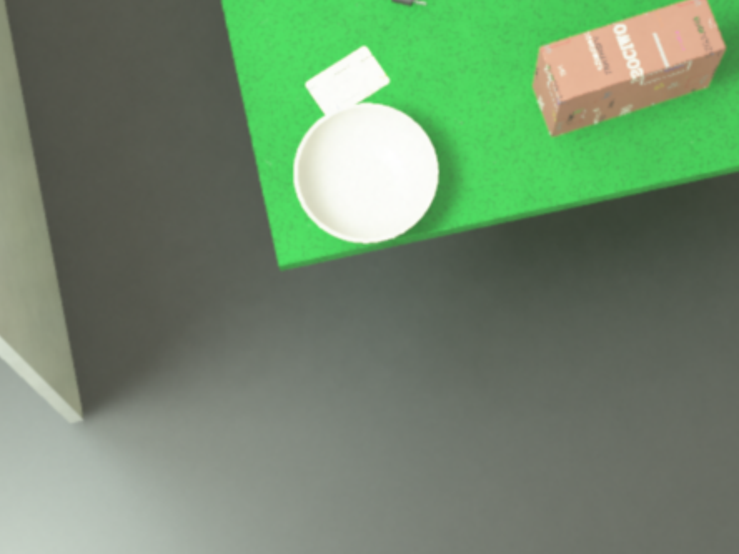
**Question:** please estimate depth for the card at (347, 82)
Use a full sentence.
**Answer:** The card at (347, 82) is at a depth of 243 cm.

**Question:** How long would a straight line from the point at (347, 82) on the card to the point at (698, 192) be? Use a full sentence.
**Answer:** A string stretched from the point at (347, 82) on the card to the point at (698, 192) would measure 82 cm.

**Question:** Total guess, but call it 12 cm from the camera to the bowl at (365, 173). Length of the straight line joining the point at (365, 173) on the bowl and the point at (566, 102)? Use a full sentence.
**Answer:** The vector from the point at (365, 173) on the bowl to the point at (566, 102) has a length of 27 cm.

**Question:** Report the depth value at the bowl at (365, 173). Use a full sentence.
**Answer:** The camera sees the bowl at (365, 173) at a depth of 240 cm.

